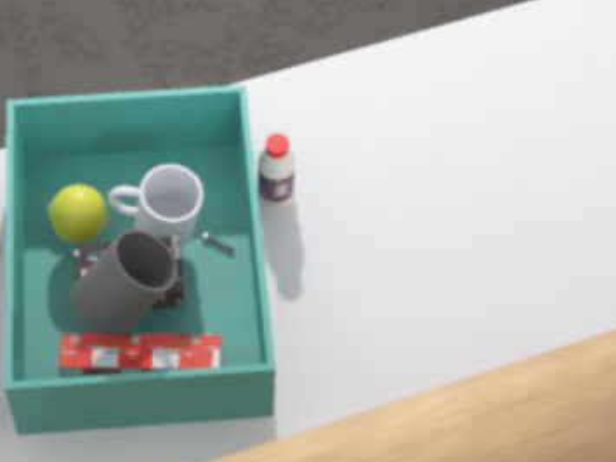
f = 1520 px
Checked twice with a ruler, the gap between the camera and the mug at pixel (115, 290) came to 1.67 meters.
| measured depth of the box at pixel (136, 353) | 1.78 meters |
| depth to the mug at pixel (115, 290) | 1.67 meters |
